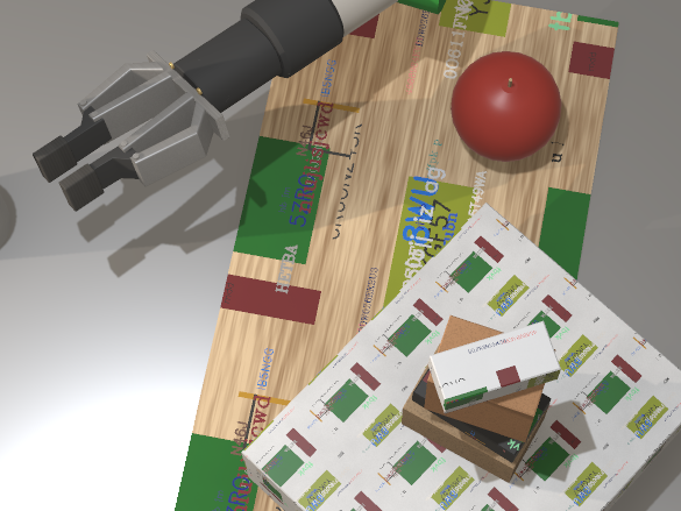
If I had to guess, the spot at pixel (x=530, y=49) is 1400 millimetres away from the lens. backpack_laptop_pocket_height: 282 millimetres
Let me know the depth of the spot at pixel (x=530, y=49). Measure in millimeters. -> 1373 millimeters.
